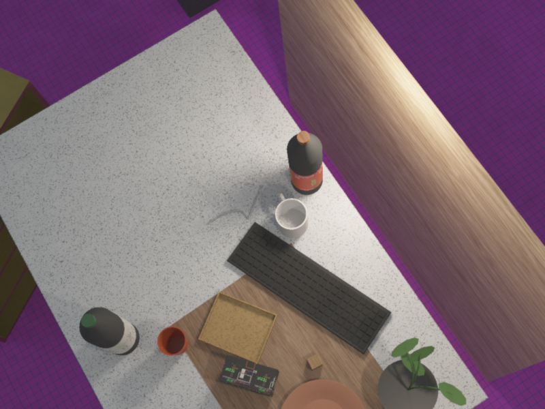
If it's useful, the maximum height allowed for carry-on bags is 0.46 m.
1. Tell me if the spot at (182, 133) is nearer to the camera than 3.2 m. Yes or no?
Yes.
